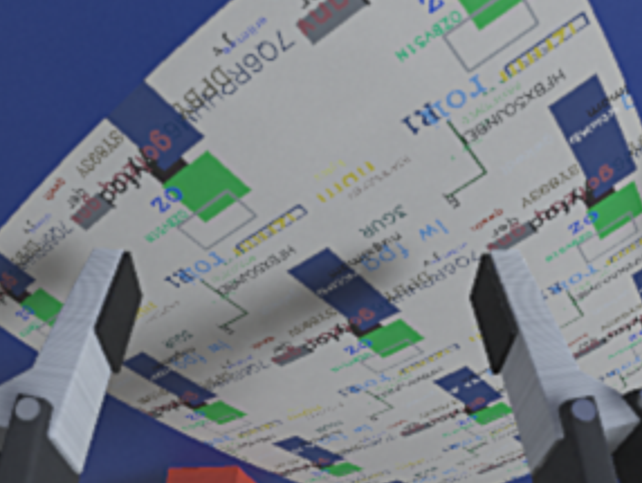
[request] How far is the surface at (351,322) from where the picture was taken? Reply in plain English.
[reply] The scene depth at the surface at (351,322) is 163 mm.
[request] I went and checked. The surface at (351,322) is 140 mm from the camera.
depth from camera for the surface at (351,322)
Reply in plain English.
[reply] The camera sees the surface at (351,322) at a depth of 140 mm.
